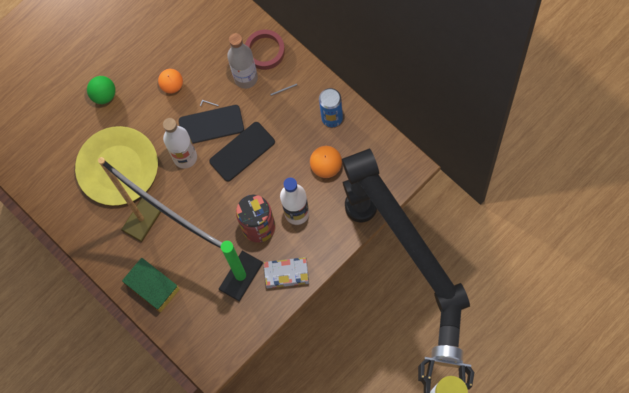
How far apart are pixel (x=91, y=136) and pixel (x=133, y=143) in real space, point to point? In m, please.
About 0.11 metres apart.
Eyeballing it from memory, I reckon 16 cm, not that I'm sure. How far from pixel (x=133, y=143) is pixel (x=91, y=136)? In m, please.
Around 0.11 metres.
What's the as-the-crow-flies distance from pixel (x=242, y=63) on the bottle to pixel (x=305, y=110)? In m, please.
Straight line: 0.22 metres.
